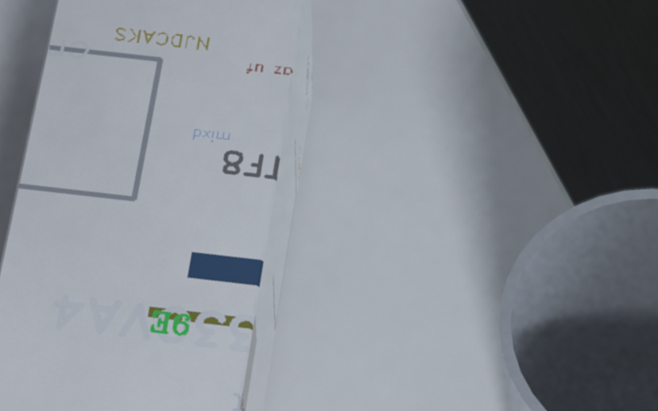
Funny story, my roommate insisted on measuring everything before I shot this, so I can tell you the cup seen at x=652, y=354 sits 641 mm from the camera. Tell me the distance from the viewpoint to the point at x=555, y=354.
630 mm
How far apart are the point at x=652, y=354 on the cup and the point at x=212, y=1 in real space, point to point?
124 mm
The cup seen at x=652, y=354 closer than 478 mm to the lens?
No
